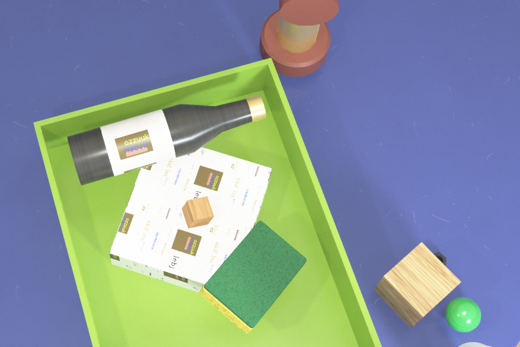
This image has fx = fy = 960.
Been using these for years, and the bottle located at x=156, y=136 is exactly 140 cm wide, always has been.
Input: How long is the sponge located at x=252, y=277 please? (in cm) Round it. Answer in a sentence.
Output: It's about 11 cm long.
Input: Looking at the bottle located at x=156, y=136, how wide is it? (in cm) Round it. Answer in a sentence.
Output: Roughly 6 cm. The 140 cm figure must have the wrong number or unit.
